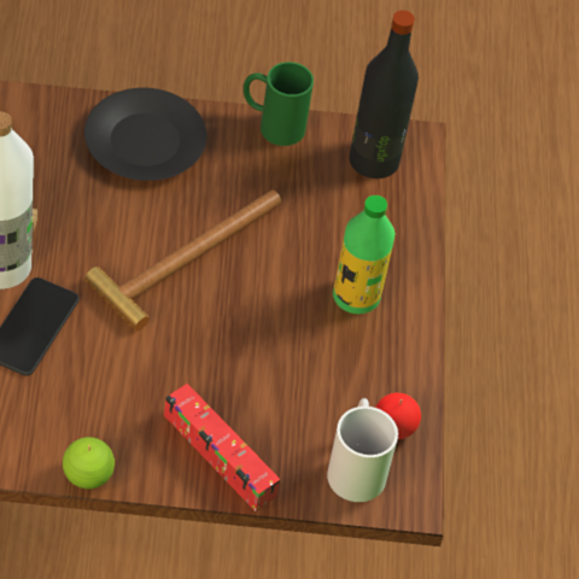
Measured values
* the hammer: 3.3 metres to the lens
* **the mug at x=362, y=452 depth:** 3.1 metres
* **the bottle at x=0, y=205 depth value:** 3.1 metres
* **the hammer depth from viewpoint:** 3.3 metres
